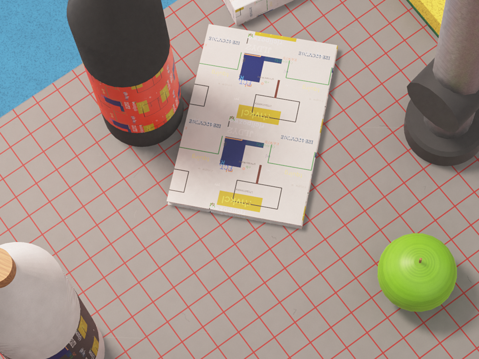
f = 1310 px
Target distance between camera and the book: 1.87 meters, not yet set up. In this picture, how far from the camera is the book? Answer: Around 1.39 meters.
